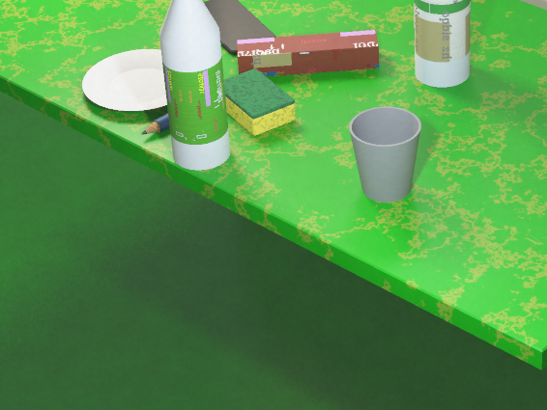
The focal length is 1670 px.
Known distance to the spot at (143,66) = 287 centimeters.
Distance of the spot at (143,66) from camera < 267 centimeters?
No

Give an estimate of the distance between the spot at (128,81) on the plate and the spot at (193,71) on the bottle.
~35 centimeters

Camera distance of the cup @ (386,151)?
~245 centimeters

